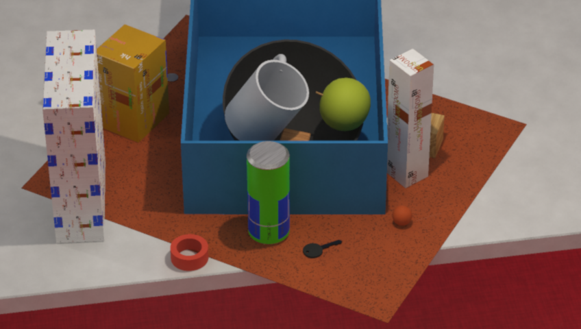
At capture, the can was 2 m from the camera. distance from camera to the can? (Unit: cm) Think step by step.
Depth ≈ 200.0 cm (given)
There's nothing to calculate: the depth is 200.0 cm.
